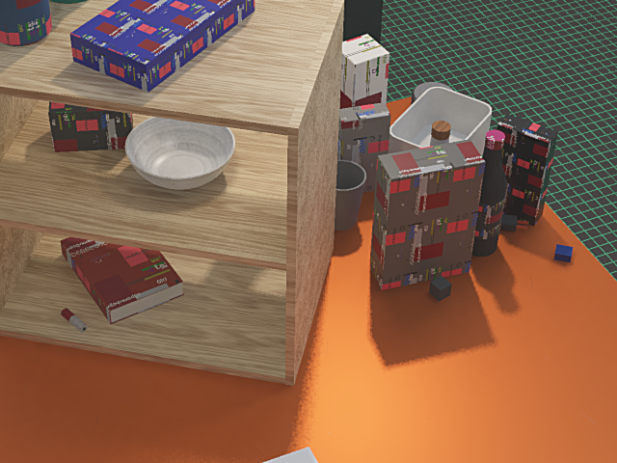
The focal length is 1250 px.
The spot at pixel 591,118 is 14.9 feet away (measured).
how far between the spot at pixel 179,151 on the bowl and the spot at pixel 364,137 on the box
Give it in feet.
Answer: Straight line: 1.5 feet.
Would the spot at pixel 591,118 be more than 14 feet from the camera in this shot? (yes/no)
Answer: yes
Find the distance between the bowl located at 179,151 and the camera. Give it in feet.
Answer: It's 7.3 feet away.
